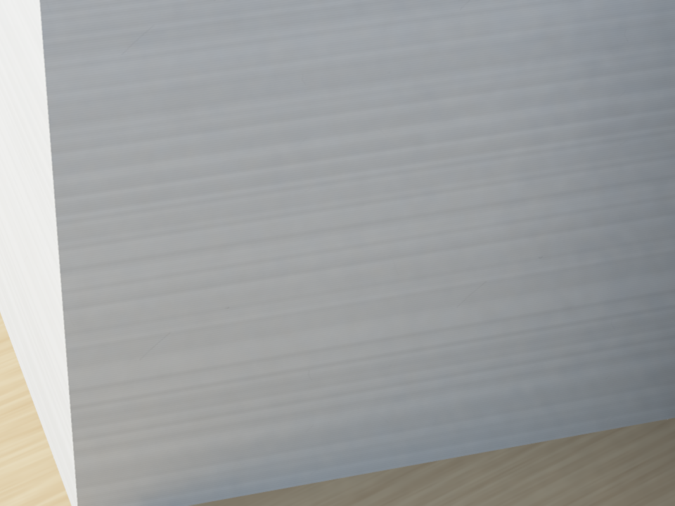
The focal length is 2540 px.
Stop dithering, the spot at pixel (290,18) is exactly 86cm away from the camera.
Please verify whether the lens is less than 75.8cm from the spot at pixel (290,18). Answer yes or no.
No
